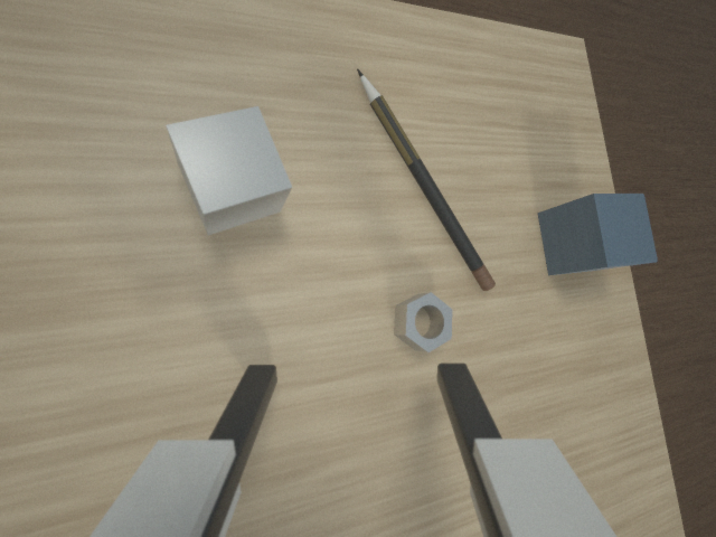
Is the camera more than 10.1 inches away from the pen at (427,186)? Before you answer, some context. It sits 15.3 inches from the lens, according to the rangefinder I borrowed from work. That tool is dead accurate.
yes

